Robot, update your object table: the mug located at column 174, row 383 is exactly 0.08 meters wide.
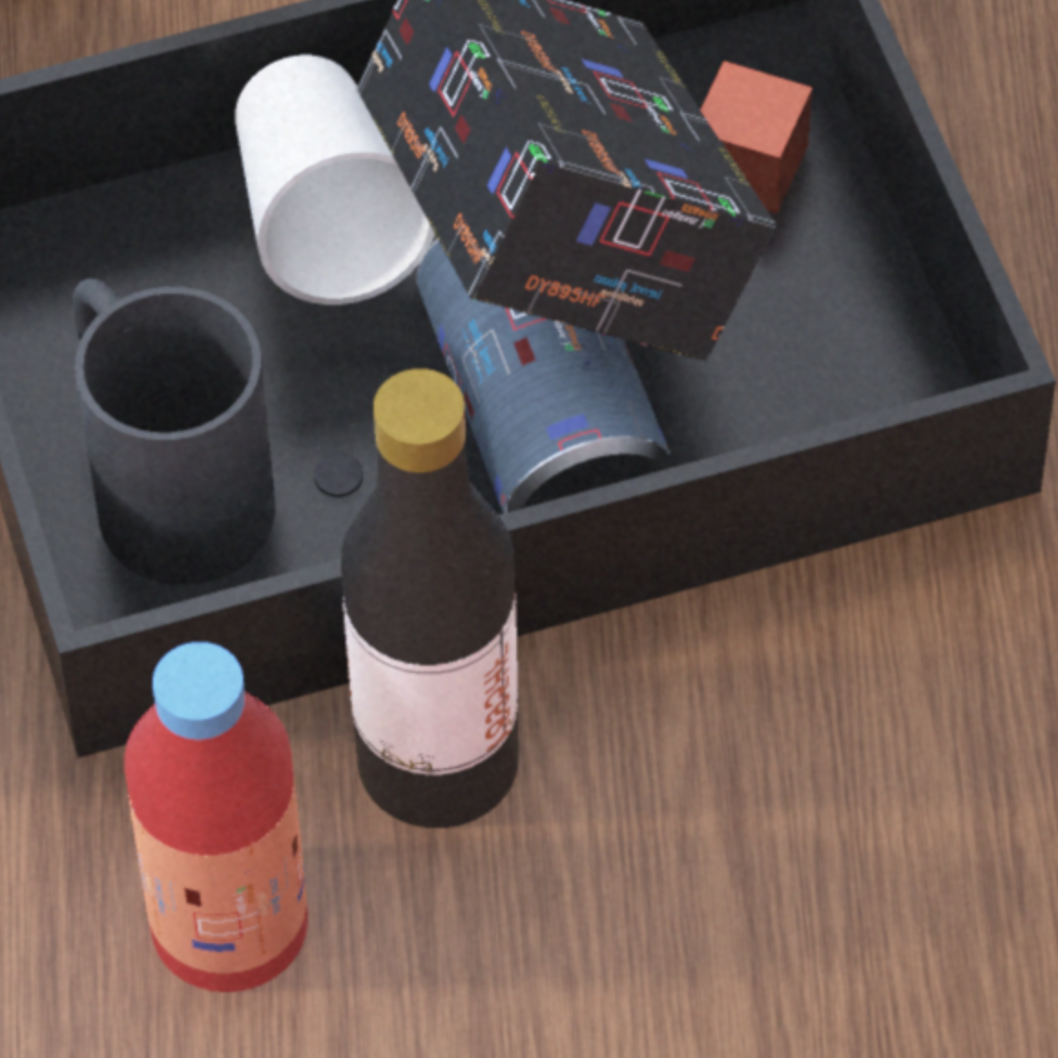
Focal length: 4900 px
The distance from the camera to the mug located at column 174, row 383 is 2.22 meters.
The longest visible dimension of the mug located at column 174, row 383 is 0.14 meters.
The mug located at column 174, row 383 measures 0.08 meters across.
